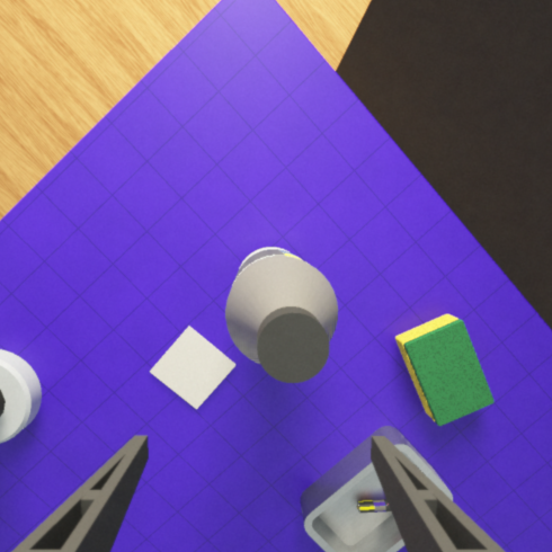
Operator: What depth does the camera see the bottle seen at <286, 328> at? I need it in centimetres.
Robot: Approx. 15 centimeters
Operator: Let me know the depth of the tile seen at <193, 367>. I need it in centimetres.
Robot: Approx. 35 centimeters
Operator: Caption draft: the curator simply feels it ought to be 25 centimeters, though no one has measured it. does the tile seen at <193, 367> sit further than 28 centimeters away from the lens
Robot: Yes
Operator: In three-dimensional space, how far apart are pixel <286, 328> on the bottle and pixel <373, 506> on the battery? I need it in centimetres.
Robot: Approx. 33 centimeters
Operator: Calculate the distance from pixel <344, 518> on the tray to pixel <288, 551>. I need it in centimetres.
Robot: Approx. 7 centimeters
